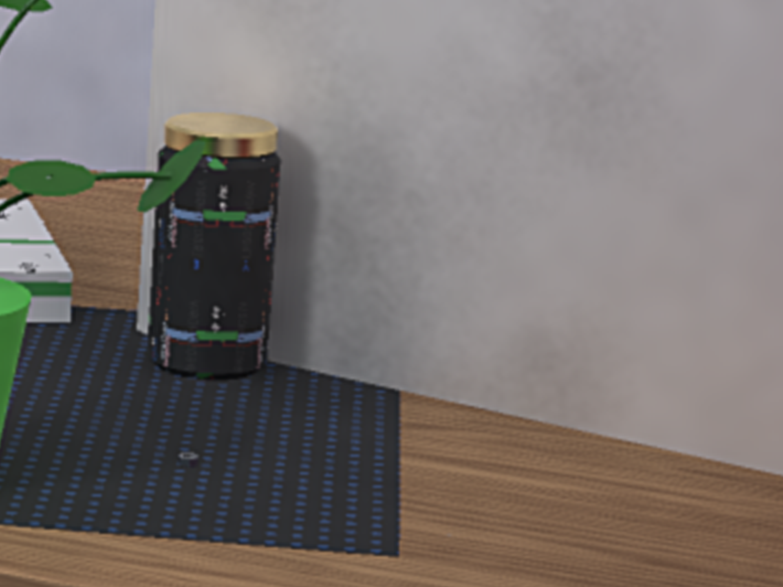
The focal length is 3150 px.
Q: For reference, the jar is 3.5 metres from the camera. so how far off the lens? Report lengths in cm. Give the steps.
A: Distance from the camera = 350.0 cm, as given
So the depth is 350.0 cm.
